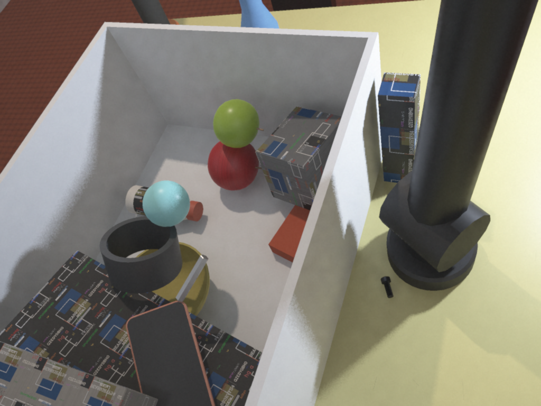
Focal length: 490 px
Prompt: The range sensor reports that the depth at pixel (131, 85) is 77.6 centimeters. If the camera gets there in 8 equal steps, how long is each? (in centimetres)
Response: 9.7 centimeters.

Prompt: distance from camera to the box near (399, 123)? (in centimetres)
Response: Roughly 59.9 centimeters.

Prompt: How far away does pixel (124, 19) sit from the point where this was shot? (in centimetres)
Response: Roughly 250.5 centimeters.

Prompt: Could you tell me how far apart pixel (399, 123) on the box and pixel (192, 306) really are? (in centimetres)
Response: Roughly 36.8 centimeters.

